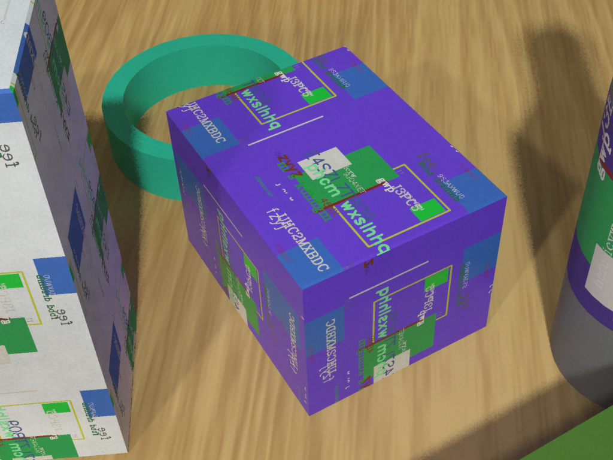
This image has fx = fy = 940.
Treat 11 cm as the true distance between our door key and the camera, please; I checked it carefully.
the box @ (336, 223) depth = 30.3 cm
